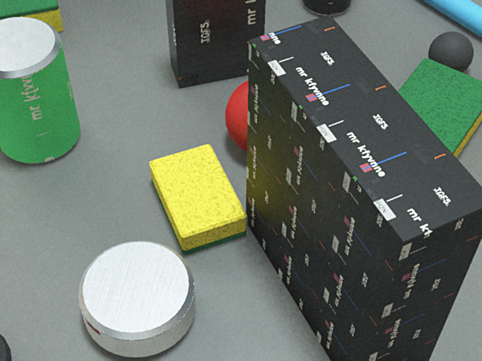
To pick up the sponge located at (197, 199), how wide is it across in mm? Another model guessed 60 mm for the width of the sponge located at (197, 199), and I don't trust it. about 58 millimeters
